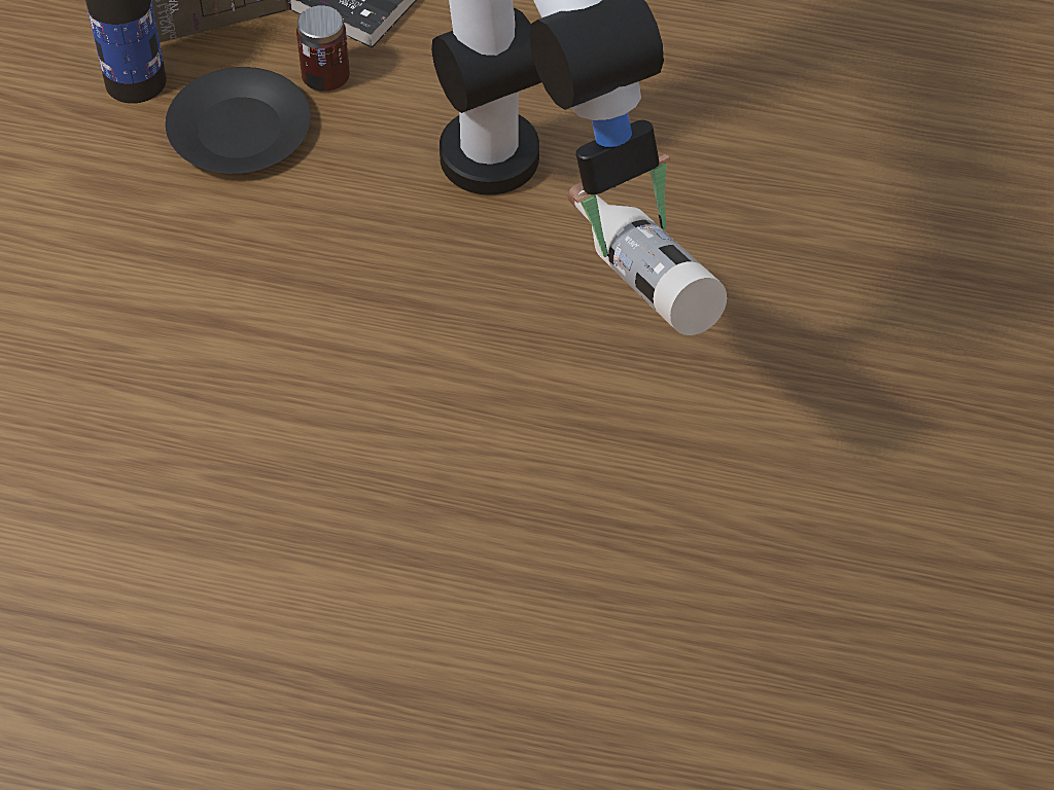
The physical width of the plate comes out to 0.2 m.
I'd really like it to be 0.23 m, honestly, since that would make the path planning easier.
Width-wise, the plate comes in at 0.2 m.
